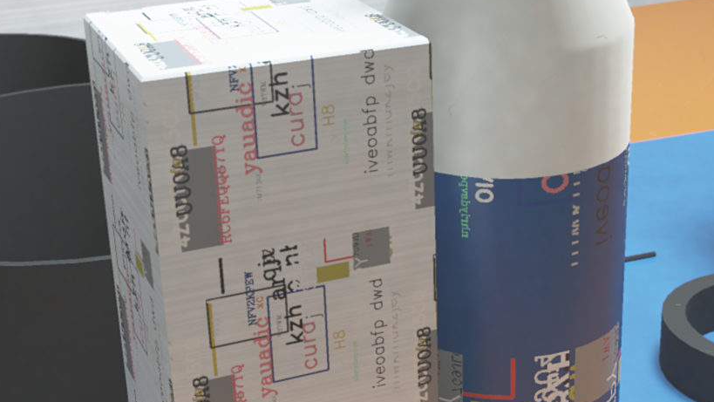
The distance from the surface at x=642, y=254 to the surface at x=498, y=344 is 304 mm.
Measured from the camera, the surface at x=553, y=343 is 400 mm away.
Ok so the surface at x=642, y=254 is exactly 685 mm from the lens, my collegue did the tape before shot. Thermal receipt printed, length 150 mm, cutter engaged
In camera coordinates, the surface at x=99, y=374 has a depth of 440 mm.
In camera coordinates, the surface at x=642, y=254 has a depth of 685 mm.
